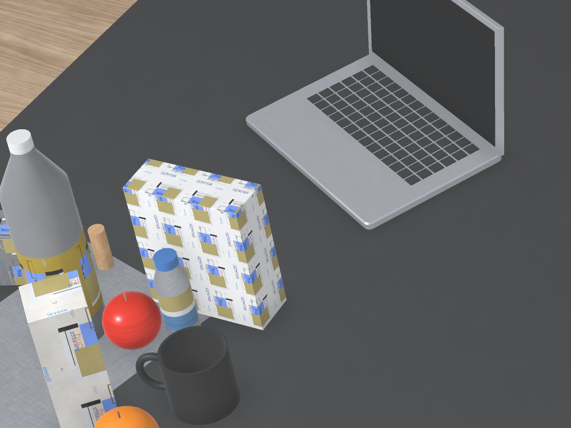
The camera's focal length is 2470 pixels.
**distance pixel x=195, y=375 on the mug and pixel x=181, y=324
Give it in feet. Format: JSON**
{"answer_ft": 0.6}

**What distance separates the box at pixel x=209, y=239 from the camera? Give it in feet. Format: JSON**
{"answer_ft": 10}

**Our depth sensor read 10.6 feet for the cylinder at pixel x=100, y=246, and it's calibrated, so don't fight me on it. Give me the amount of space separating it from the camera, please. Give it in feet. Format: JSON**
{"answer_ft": 10.6}

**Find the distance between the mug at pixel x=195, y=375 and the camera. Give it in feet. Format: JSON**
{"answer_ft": 9.7}

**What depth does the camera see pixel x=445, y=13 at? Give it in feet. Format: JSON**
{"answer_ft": 10.8}

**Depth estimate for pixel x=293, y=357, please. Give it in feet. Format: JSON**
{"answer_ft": 10}

